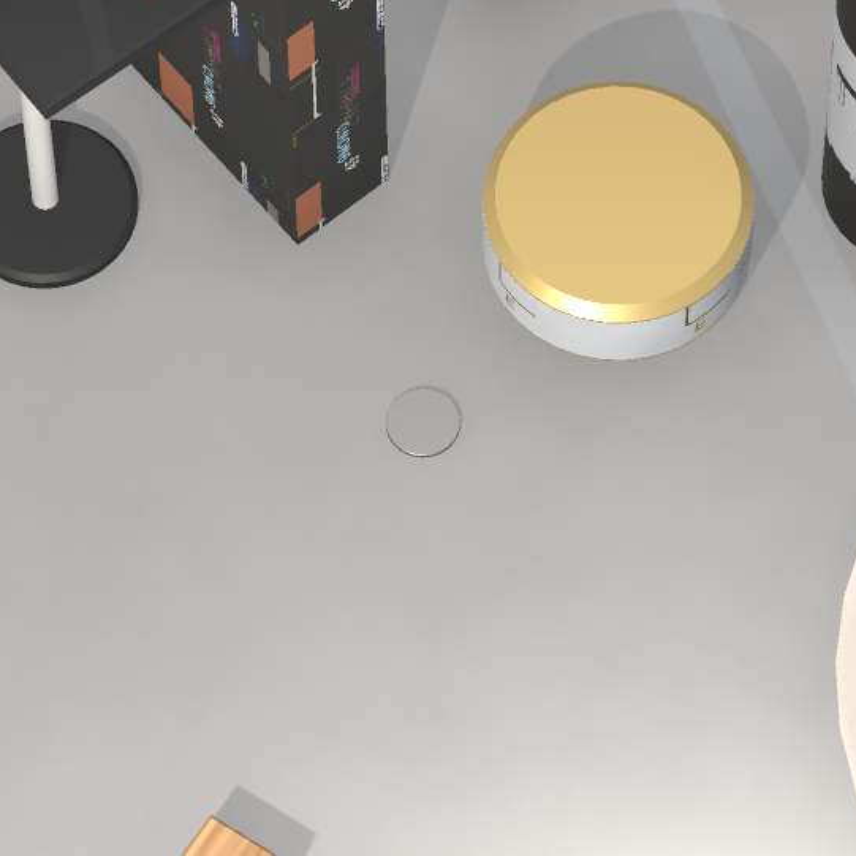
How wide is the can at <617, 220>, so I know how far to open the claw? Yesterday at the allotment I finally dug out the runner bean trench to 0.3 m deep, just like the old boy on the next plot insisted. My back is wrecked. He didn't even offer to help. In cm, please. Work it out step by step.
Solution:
Depth: about 232.3 cm
Edge pixels: (483, 220), (752, 220)
Apparent size = 752 - 483 = 269 px
Focal length: about 7470 px
Actual size = depth * apparent size / focal length = 232.3 * 269 / 7470 = 8.4 cm
